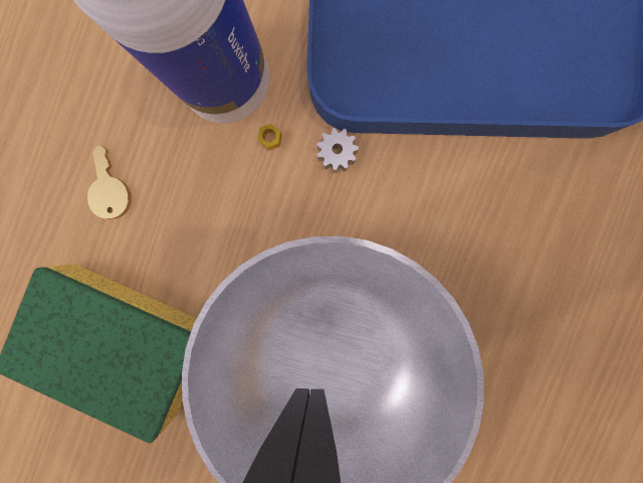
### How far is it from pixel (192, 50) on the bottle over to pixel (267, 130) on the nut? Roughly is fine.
7cm

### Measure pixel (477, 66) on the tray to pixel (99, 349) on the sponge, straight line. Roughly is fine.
27cm

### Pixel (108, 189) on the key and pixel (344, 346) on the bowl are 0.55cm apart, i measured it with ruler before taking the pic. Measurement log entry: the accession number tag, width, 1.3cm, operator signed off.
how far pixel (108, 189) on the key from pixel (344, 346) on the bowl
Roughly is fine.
That 0.55cm doesn't fit this picture. I'd estimate 18cm.

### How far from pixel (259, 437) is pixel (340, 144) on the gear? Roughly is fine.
17cm

